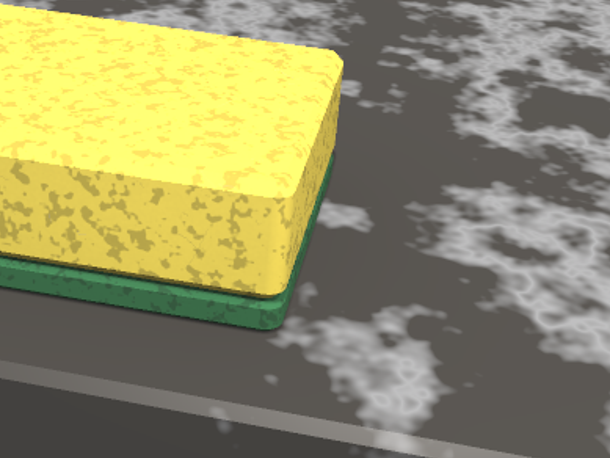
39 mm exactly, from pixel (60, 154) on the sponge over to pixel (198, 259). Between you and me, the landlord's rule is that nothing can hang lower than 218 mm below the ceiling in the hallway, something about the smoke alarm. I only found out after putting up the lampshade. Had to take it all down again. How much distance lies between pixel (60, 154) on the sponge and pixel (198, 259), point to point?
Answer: I get 39 mm.
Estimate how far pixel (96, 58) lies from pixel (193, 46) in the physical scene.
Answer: 28 mm
